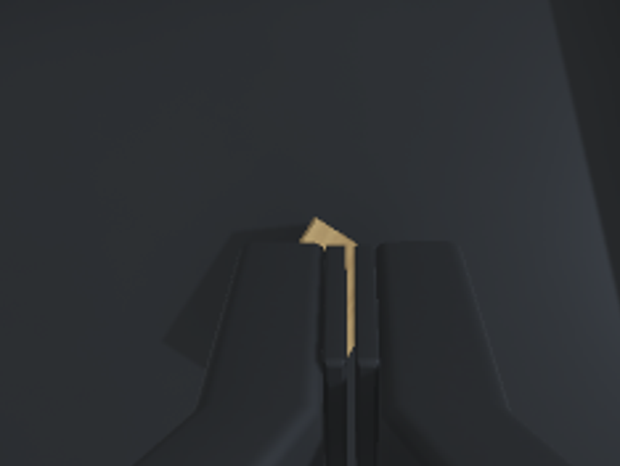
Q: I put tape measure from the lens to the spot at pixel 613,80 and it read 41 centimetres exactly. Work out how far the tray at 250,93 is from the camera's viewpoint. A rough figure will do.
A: 40 centimetres
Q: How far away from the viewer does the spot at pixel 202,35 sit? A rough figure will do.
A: 40 centimetres
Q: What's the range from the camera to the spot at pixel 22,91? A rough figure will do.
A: 40 centimetres
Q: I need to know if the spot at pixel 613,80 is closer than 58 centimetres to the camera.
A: yes
